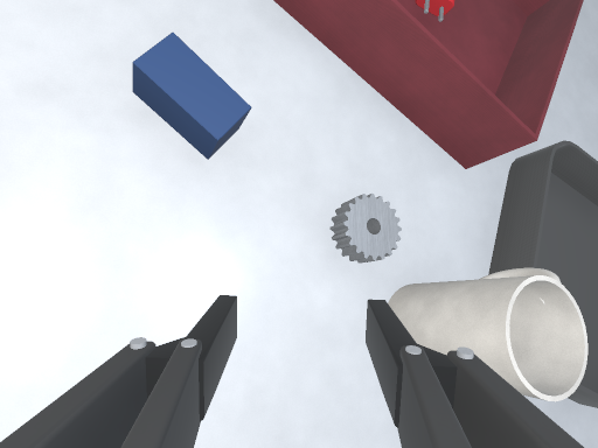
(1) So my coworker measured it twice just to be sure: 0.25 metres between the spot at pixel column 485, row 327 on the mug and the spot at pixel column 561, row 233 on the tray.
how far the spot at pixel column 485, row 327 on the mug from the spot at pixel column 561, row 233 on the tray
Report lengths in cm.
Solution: 25 centimeters
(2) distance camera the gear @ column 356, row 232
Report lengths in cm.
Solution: 26.5 centimeters
